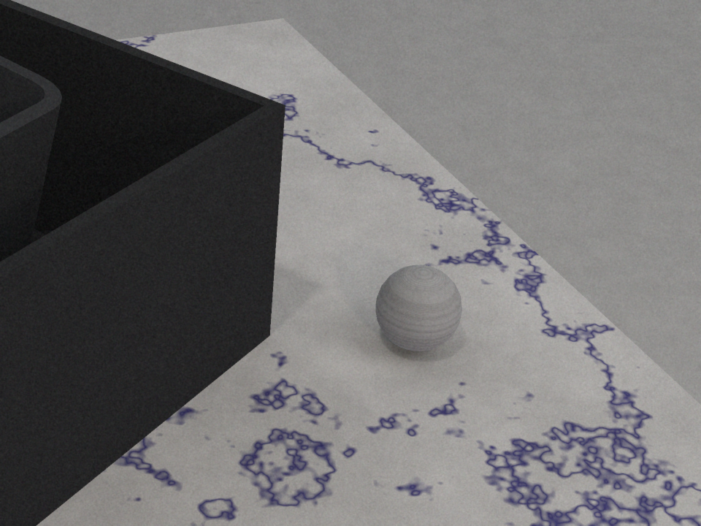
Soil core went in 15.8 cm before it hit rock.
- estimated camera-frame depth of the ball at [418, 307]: 58.6 cm
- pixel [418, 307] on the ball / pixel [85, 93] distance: 18 cm
